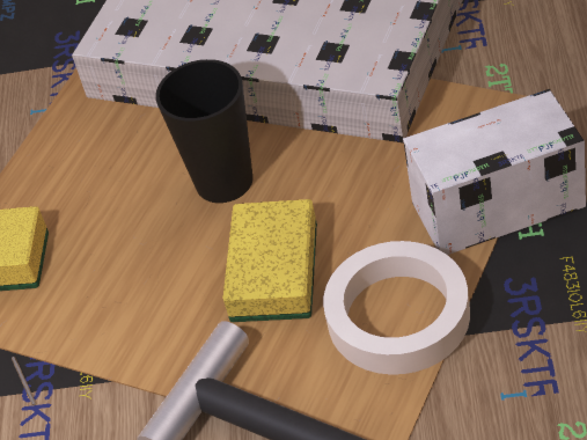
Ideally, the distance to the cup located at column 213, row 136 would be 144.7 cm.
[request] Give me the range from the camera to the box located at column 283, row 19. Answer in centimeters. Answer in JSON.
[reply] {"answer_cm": 128.6}
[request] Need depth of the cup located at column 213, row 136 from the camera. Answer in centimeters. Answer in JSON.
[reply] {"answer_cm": 115.9}
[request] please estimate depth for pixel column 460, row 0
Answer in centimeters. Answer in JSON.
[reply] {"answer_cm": 133.6}
